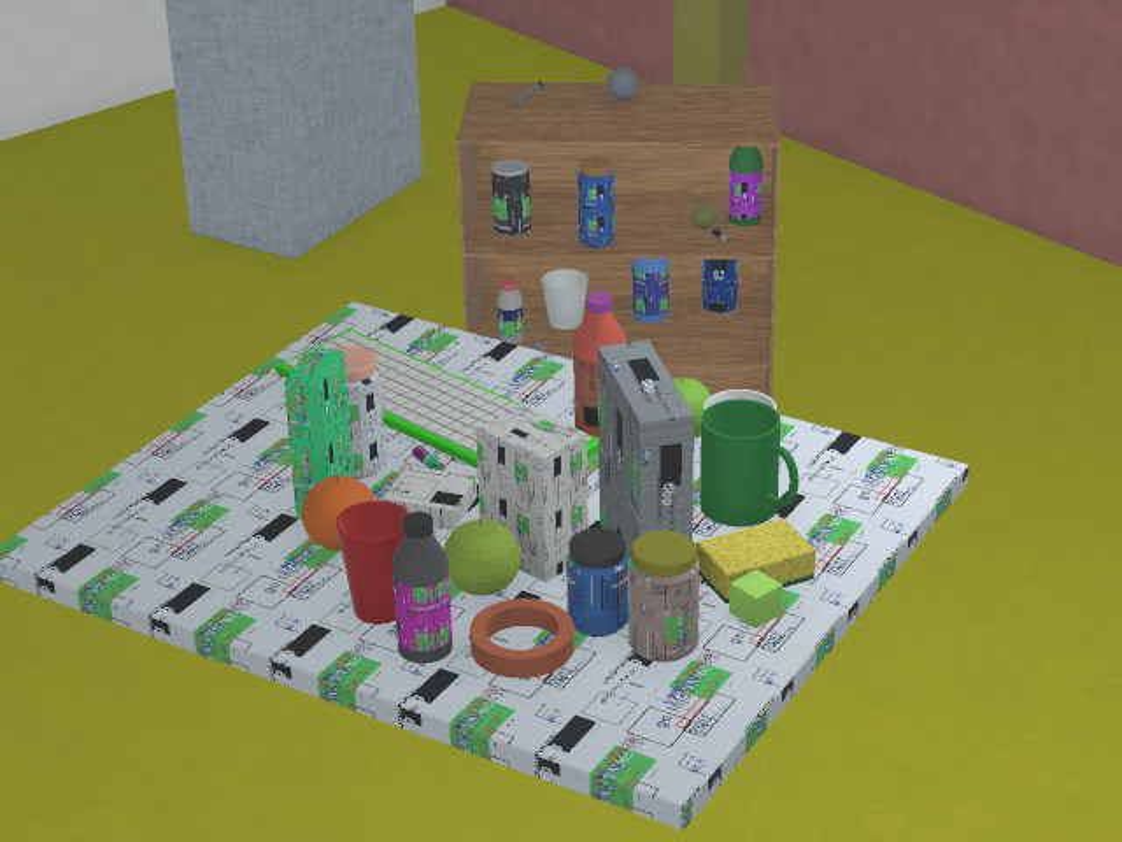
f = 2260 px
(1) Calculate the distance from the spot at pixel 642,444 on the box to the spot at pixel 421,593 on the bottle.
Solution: 0.27 m
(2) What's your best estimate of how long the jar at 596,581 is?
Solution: 0.11 m
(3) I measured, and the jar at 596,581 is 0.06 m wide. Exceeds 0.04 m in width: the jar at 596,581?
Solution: Yes
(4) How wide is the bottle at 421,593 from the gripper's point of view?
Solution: 0.05 m
